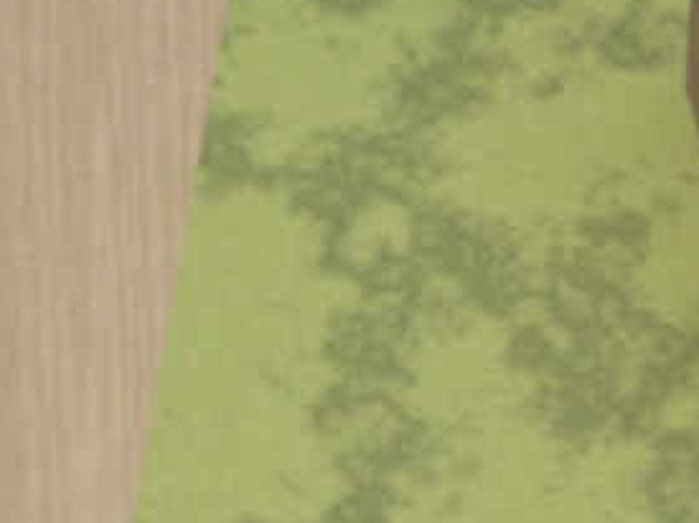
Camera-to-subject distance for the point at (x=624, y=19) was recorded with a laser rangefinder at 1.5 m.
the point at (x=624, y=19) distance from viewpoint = 1.5 m
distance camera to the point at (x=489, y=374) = 1.38 m
